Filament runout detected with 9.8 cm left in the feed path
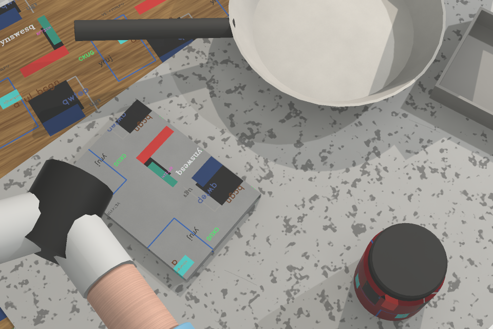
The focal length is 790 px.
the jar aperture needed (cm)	7.5
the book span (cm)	17.5
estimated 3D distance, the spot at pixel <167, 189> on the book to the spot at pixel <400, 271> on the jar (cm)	26
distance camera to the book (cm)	82.5
